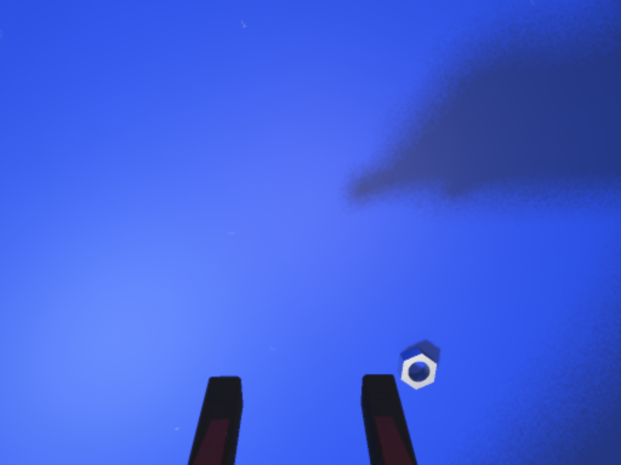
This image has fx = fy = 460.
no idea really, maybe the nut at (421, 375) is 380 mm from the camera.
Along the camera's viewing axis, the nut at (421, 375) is 224 mm out.
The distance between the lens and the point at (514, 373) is 230 mm.
